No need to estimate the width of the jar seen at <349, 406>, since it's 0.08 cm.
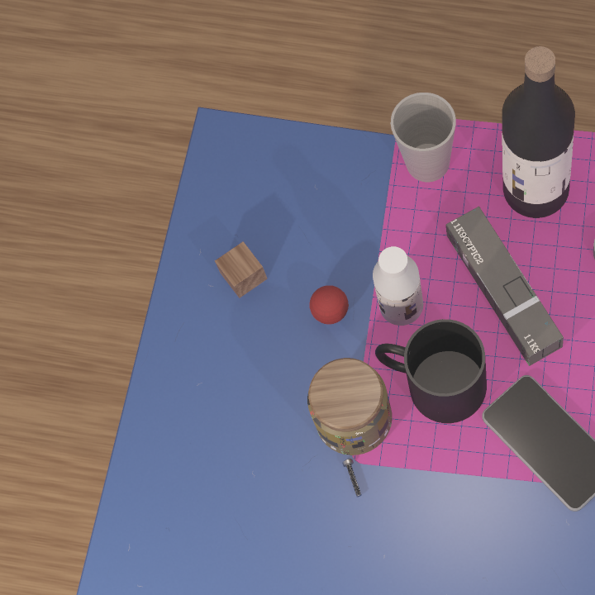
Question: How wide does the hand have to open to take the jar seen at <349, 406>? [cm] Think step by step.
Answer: 0.08 cm can't be right, so I'll go by the picture.
Depth ≈ 168.6 cm
Endpoints: (313, 421), (386, 392)
Apparent span = sqrt((386 - 313)^2 + (421 - 392)^2) = 79 px
Focal length ≈ 1650 px
Real span = depth * apparent span / focal length = 168.6 * 79 / 1650 = 8.1 cm
